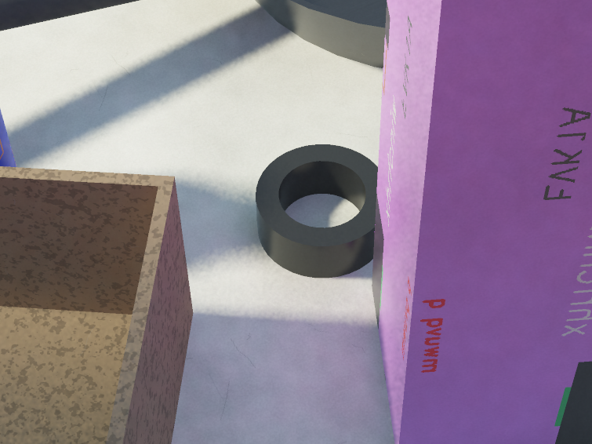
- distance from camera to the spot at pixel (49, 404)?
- 43 cm.
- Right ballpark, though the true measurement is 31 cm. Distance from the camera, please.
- 31 cm.
